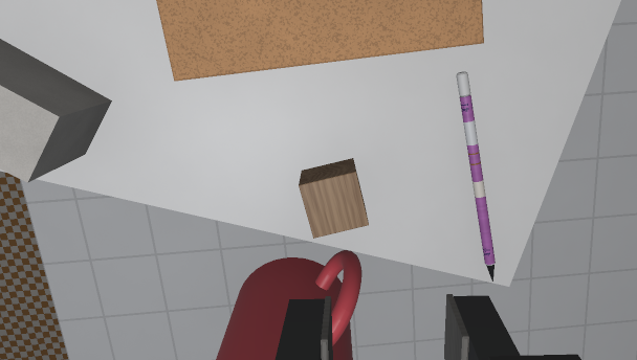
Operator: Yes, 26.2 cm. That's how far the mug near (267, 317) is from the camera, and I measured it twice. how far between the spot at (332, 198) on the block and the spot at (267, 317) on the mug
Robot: 7.3 cm
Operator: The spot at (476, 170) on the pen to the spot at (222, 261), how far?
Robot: 17.3 cm
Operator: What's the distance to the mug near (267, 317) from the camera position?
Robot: 26.2 cm
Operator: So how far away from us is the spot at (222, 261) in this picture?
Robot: 33.4 cm
